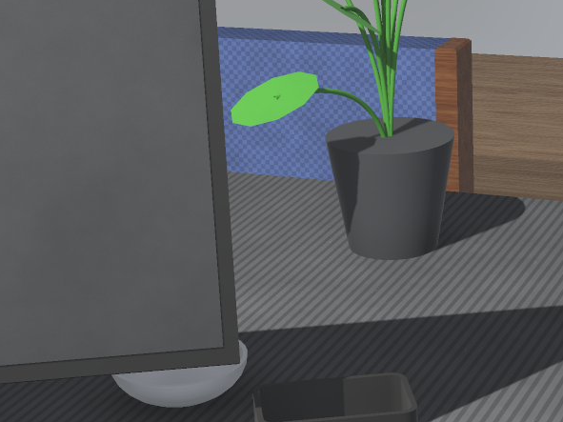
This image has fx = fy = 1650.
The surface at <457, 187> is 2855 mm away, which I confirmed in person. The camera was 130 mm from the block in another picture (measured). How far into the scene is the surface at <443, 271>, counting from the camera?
Roughly 1500 mm
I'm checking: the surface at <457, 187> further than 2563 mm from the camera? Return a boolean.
True
